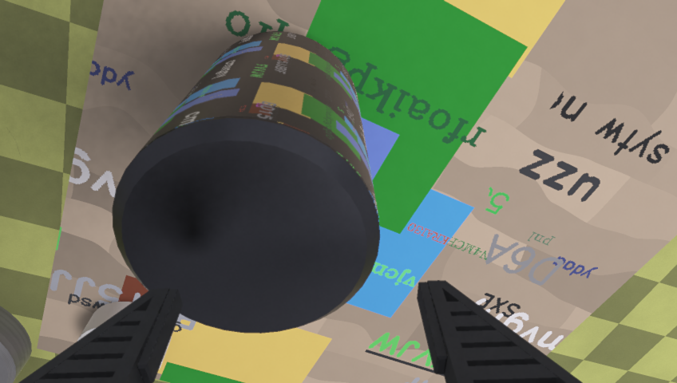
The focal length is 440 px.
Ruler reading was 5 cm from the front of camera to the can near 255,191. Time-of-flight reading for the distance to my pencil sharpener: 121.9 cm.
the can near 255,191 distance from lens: 5 cm
